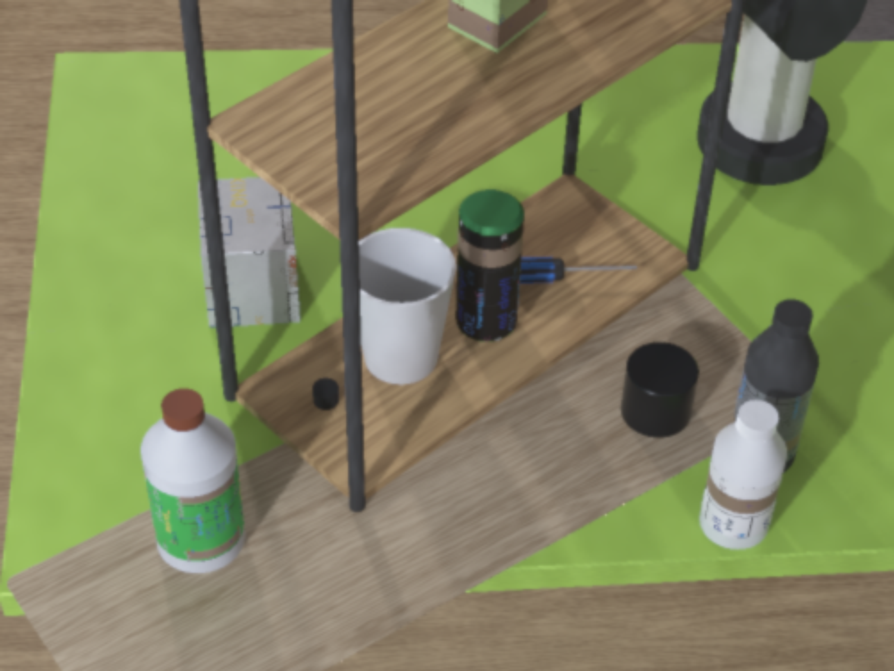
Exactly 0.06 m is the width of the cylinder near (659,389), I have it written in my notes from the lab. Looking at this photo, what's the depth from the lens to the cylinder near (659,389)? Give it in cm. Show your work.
True span ≈ 6.0 cm, as given
Edge pixels: (623, 383), (695, 395)
Span in pixels = sqrt((695 - 623)^2 + (395 - 383)^2) = 73 px
Focal length ≈ 1840 px
Distance = focal length * true span / span in pixels = 1840 * 6.0 / 73 = 151.2 cm
